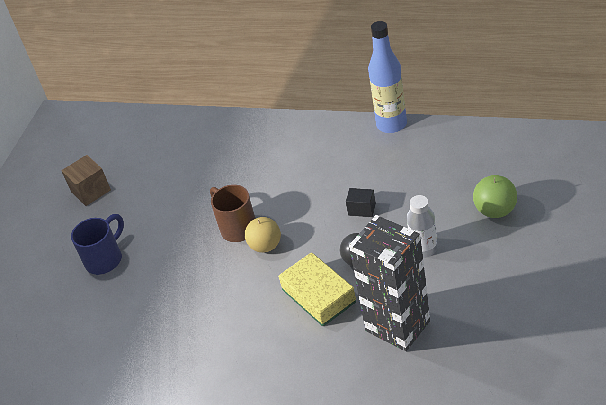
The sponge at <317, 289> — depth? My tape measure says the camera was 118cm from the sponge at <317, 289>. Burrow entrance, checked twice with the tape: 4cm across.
118cm

